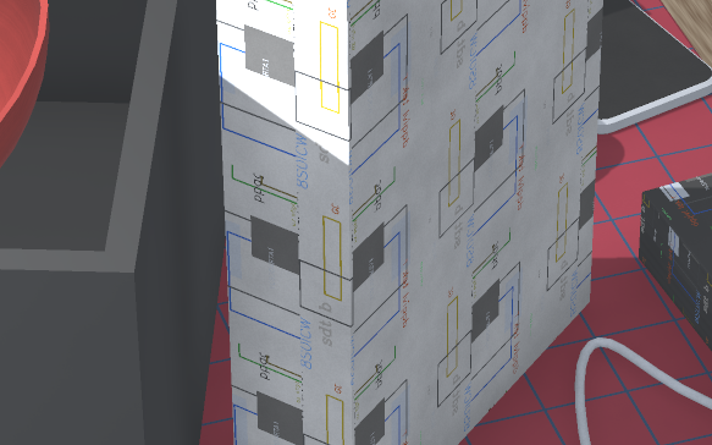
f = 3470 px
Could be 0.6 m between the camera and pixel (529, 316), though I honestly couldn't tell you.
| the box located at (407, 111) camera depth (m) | 1.27 |
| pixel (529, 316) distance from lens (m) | 1.43 |
